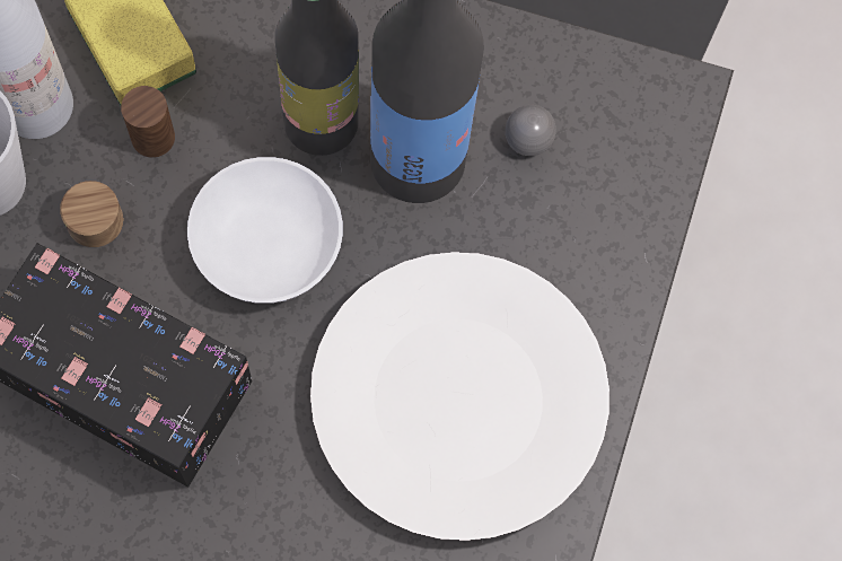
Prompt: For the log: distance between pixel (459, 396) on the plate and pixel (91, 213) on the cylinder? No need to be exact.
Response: 32 cm

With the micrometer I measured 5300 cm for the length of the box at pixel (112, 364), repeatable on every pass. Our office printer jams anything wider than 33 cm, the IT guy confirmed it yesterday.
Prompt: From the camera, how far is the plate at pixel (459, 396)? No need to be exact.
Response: 117 cm

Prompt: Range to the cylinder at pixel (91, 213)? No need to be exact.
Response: 119 cm

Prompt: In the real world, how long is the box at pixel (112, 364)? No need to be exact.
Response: About 19 cm, going by the photo. Is 5300 cm a typo?

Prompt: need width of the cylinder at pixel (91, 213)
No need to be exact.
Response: 4 cm

